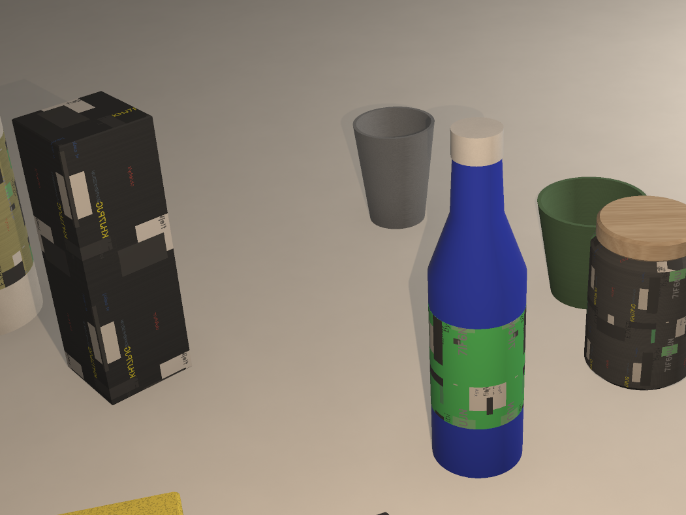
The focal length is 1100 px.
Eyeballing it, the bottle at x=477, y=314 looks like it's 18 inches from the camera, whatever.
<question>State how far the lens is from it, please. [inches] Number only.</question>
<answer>25.3</answer>
